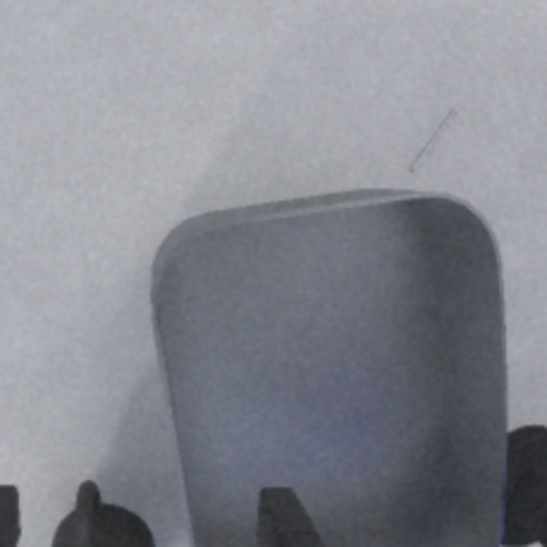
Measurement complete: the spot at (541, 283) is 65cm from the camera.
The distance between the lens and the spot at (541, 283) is 65cm.
